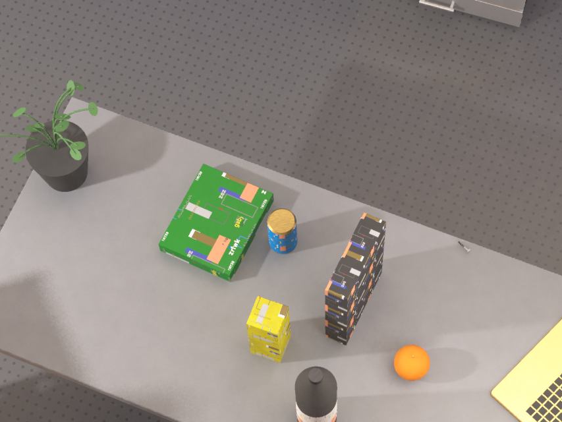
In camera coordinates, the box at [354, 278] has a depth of 10.1 feet.
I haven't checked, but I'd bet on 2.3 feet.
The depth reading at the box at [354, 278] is 10.1 feet.
